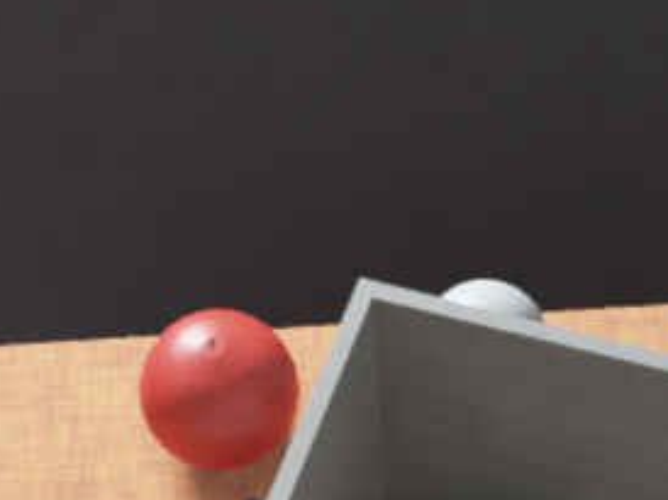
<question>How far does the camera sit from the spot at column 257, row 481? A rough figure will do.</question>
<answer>Somewhere near 1.5 meters.</answer>
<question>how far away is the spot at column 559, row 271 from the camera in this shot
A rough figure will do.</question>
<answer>I'd estimate 2.1 meters.</answer>
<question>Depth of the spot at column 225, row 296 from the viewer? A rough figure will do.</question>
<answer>Close to 2.1 meters.</answer>
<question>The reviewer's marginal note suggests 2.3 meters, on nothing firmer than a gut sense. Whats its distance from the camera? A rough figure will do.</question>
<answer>Looks like 2.1 meters.</answer>
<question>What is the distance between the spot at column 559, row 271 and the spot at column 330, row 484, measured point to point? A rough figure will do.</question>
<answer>Straight line: 0.8 meters.</answer>
